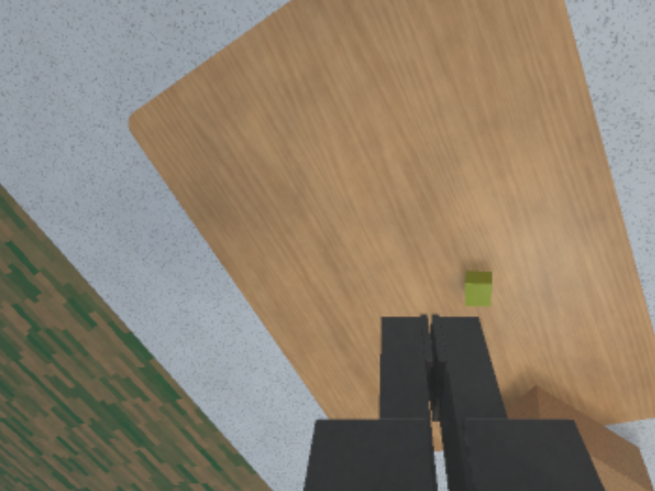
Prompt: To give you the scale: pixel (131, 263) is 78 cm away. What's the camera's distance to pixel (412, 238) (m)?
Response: approximately 0.576 metres

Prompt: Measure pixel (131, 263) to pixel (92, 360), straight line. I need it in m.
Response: approximately 2.372 metres

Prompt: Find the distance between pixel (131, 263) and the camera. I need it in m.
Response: 0.78 metres

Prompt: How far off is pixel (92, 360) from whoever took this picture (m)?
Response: approximately 2.779 metres

